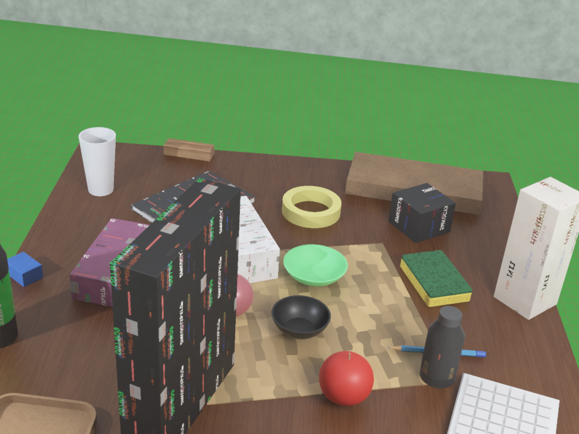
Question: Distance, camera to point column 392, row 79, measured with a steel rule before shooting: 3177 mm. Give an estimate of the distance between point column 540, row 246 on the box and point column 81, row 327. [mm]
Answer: 566 mm

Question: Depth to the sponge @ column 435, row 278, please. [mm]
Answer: 1101 mm

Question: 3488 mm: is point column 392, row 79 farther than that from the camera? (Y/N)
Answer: N

